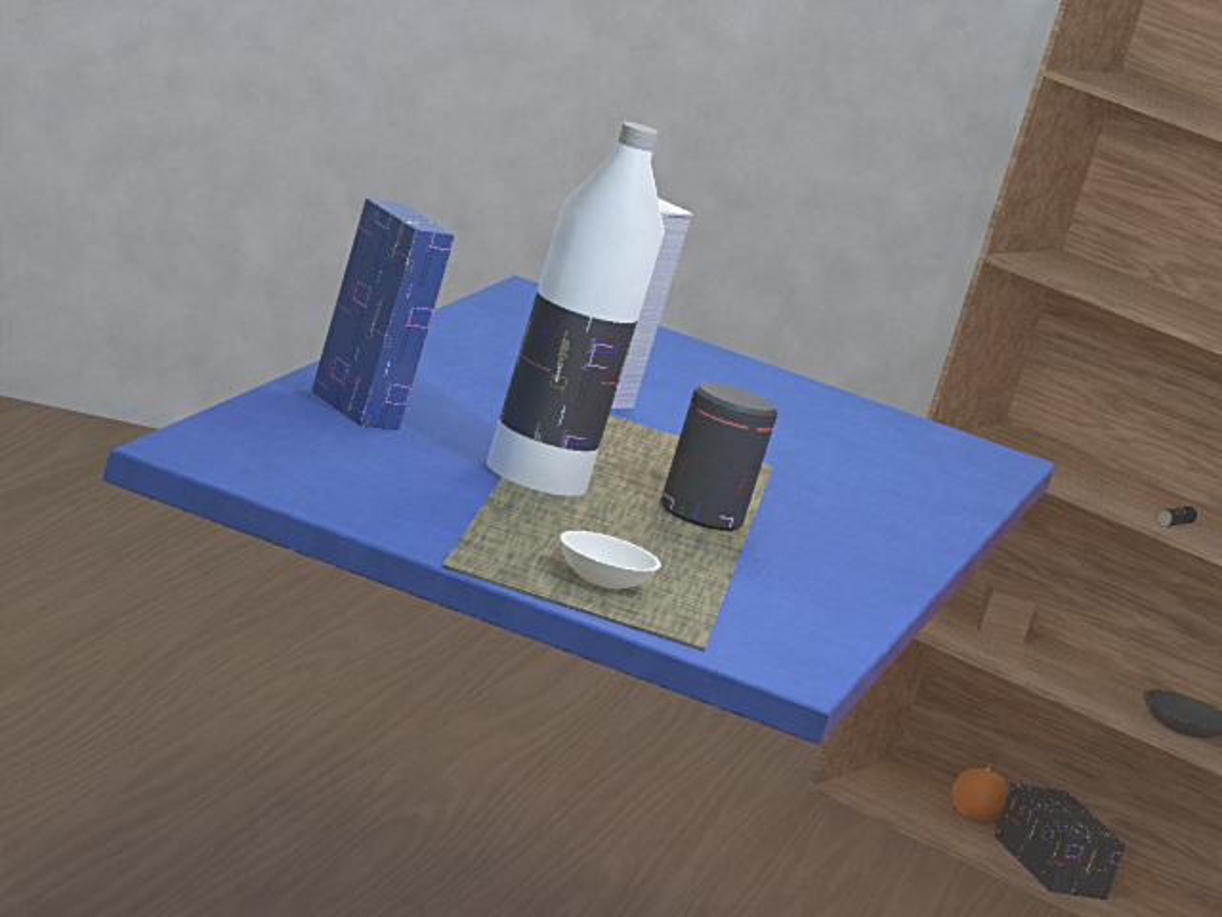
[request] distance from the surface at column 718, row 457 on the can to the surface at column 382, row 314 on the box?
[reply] 0.31 m
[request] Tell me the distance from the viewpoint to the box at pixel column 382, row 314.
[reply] 3.34 m
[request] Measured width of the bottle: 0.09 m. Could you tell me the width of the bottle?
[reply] 0.09 m
